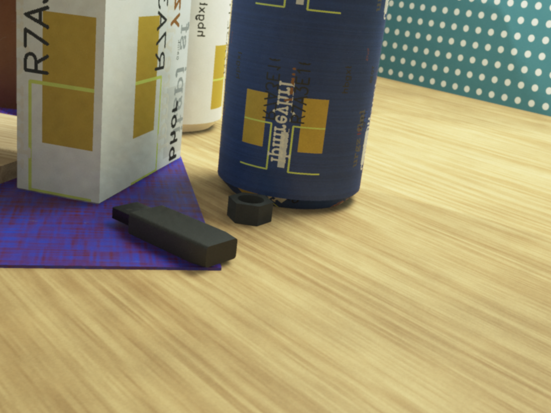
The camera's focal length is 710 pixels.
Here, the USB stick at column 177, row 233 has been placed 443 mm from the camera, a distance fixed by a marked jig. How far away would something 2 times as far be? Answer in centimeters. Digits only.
88.6
